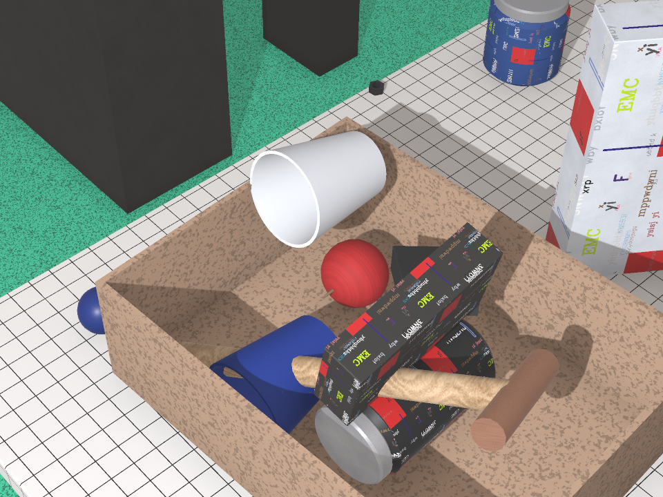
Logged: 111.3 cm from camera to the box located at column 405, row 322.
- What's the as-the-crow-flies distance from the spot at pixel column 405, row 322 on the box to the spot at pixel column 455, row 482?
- Going straight from the spot at pixel column 405, row 322 on the box to the spot at pixel column 455, row 482 covers 23.2 cm.
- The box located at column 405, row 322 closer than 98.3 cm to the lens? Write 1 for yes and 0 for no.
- 0
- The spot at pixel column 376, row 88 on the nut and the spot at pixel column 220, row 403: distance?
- From the spot at pixel column 376, row 88 on the nut to the spot at pixel column 220, row 403 it is 70.5 cm.
